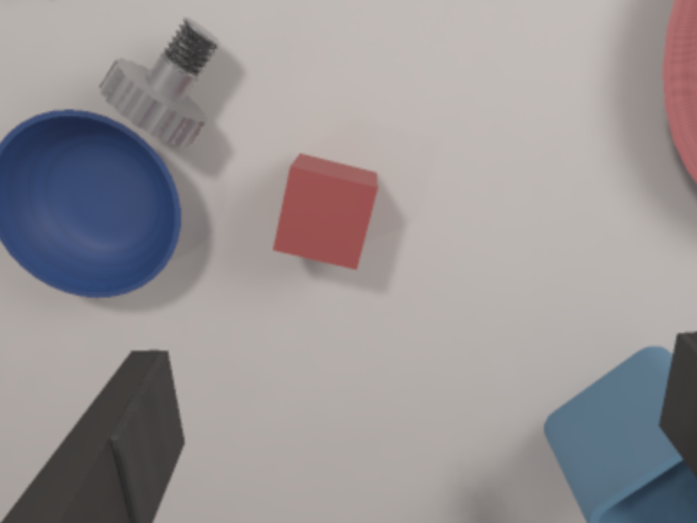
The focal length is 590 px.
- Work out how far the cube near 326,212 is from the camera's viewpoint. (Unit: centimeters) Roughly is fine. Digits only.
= 28
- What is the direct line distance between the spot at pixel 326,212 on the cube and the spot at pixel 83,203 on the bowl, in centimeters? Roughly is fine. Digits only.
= 14
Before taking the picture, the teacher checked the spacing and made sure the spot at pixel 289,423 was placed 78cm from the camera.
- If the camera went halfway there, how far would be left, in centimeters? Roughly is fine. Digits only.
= 39
